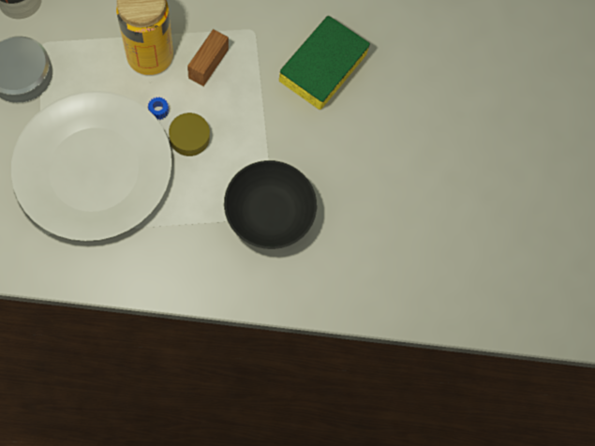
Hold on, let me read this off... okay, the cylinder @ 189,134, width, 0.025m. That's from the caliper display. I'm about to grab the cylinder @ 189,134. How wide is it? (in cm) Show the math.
Real size = 2.5 cm (your figure)
No estimate is needed, so the answer is 2.5 cm.
